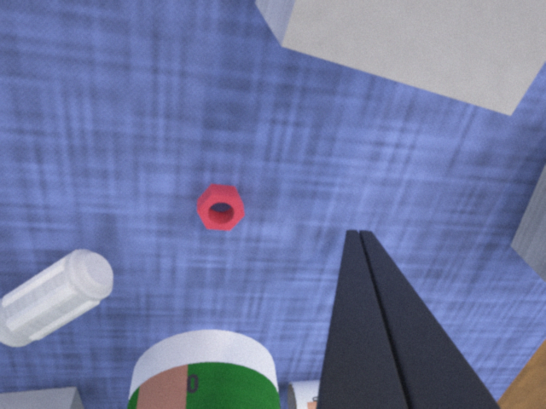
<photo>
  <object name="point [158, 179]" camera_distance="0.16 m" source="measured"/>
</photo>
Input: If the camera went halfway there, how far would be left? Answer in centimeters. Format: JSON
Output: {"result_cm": 8}
